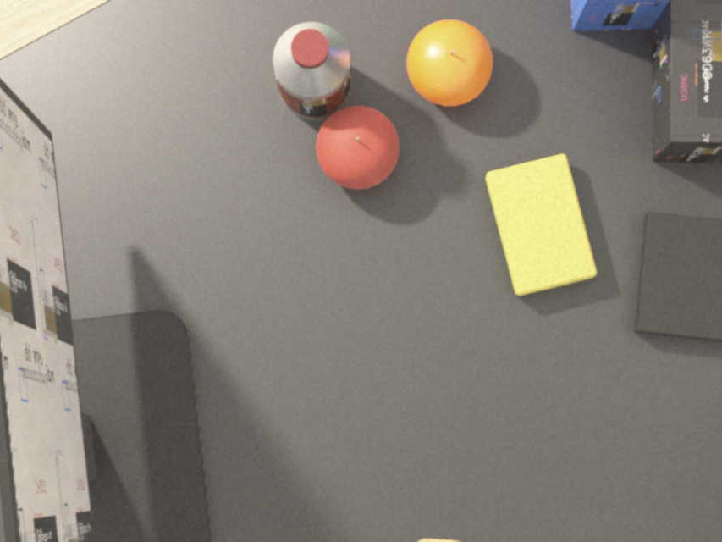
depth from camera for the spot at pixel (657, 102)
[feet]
I'd say 5.1 ft.
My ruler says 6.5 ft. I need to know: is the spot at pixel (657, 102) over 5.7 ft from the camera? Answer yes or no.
Yes
